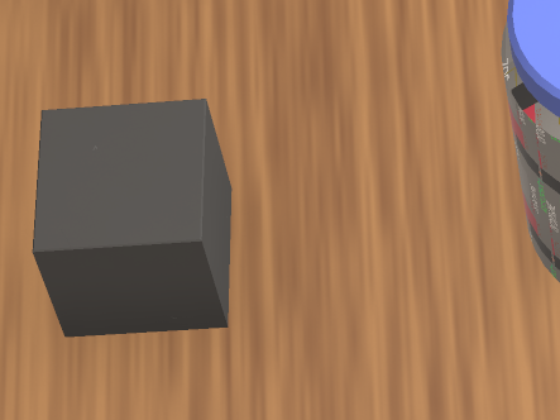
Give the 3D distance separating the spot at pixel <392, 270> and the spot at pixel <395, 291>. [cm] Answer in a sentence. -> The vector from the spot at pixel <392, 270> to the spot at pixel <395, 291> has a length of 1 centimetre.
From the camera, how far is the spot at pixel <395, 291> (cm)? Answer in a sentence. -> Relative to the camera, the spot at pixel <395, 291> sits at a depth of 119 centimetres.
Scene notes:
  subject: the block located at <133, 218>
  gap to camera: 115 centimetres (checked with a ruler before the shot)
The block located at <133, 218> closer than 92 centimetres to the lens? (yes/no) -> No
